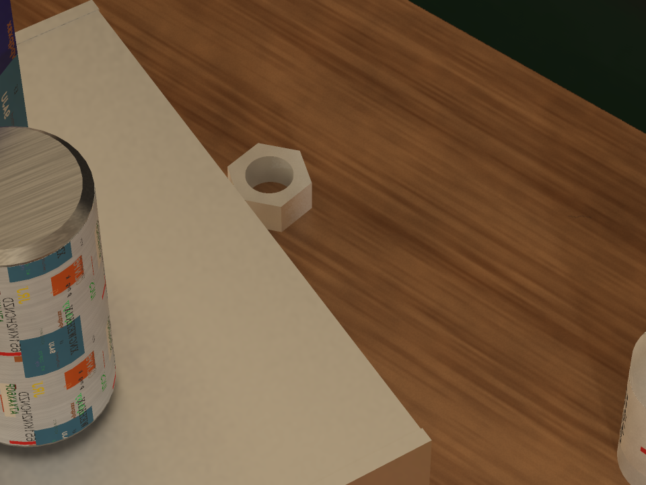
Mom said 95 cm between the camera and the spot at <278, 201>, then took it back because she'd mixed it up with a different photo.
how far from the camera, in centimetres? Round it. 127 cm
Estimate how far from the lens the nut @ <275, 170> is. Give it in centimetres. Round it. 130 cm
